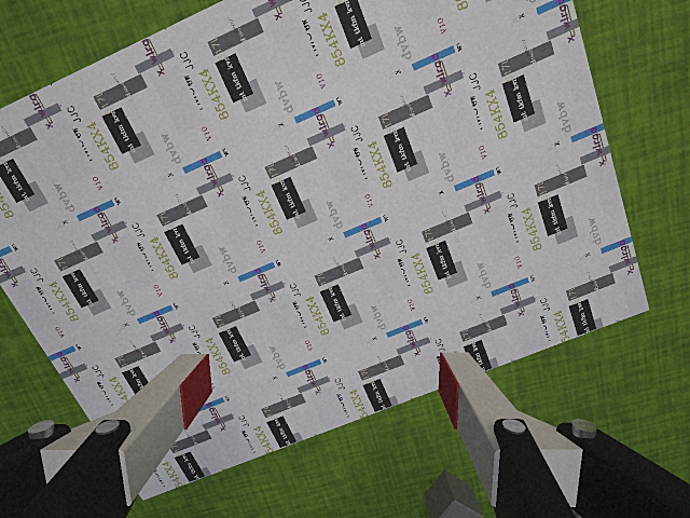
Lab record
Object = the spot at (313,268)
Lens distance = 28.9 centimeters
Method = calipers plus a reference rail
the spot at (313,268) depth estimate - 28.9 centimeters.
